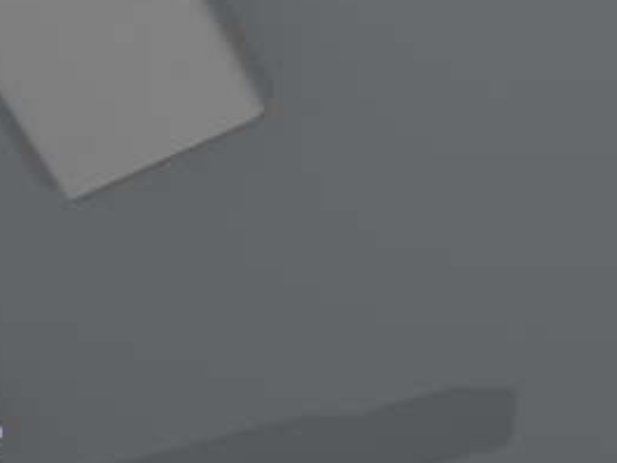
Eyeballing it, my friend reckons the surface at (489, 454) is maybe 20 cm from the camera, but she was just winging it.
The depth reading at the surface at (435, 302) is 21 cm.
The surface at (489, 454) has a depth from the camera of 23 cm.
